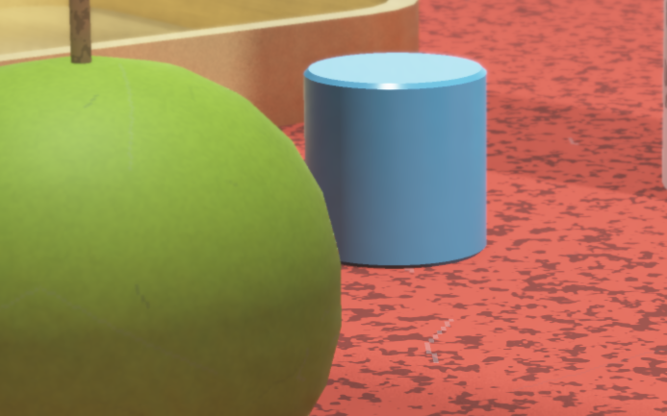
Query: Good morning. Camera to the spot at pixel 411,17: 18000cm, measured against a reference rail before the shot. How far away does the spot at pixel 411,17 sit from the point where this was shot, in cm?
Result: About 62cm, going by the photo. Is 18000cm a typo?
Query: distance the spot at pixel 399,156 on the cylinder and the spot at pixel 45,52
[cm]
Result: 11.3cm
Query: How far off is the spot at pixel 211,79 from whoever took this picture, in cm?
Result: 58.7cm
